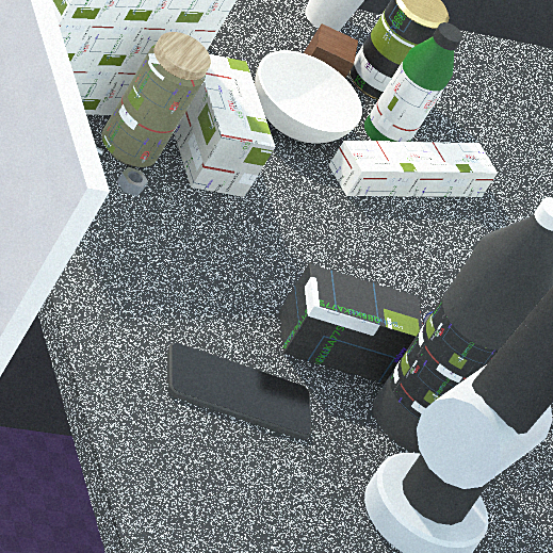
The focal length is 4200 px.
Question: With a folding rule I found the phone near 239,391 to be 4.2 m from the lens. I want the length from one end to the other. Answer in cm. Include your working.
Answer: Distance = 420.0 cm (your figure)
Endpoints: (167, 367), (310, 414)
Size in pixels = √((310 - 167)² + (414 - 367)²) = 151 px
Real size = distance · size in pixels / focal length = 420.0 · 151 / 4200 = 15.1 cm
